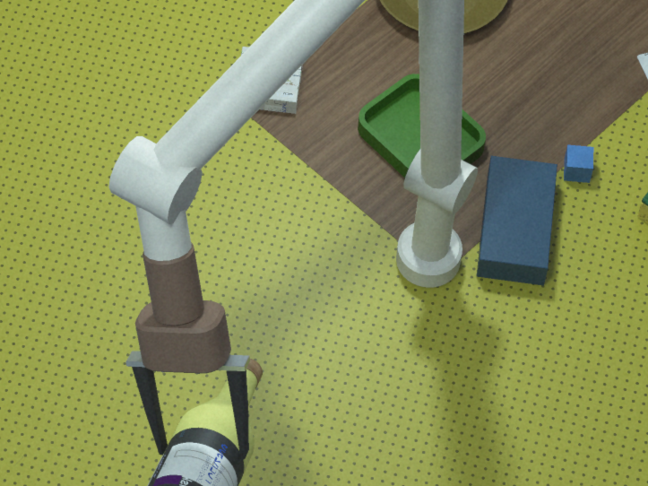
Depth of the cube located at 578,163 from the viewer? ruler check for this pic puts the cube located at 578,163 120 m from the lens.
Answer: That 120 m doesn't fit this picture. I'd estimate 2.73 m.
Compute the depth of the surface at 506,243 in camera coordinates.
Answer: roughly 2.66 m
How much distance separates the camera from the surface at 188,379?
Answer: roughly 2.59 m
